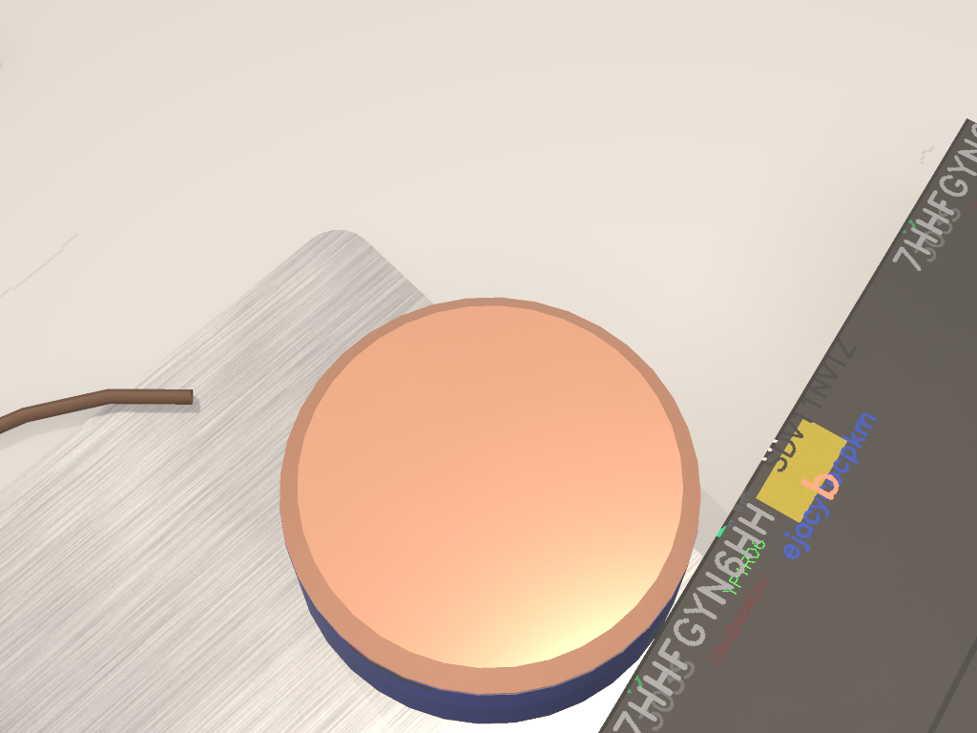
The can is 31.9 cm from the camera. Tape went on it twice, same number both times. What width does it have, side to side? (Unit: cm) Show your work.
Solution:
Distance from the camera = 31.9 cm (your figure)
Opposite edges: (297, 579), (690, 438)
Apparent size = √((690 - 297)² + (579 - 438)²) = 418 px
Focal length ≈ 1600 px
Actual size = distance from the camera × apparent size / focal length = 31.9 × 418 / 1600 = 8.3 cm
